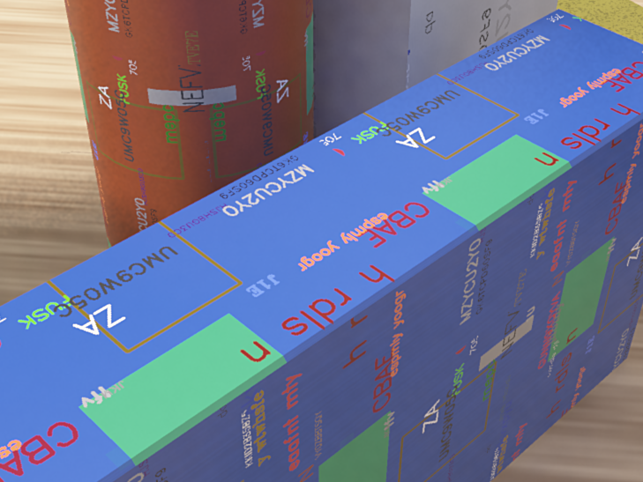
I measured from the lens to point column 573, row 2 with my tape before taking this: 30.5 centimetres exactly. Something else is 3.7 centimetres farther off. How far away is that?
34.2 centimetres
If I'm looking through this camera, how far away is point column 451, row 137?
Approx. 16.5 centimetres
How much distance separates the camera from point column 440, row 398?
Approx. 16.7 centimetres
